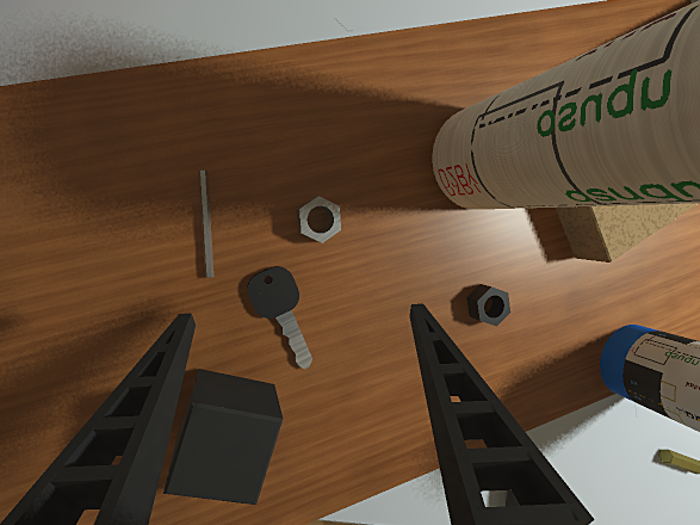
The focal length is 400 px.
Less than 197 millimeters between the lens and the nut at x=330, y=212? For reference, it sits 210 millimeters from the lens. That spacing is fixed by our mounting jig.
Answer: no
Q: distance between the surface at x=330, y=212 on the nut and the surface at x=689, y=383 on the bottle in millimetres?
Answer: 223 millimeters
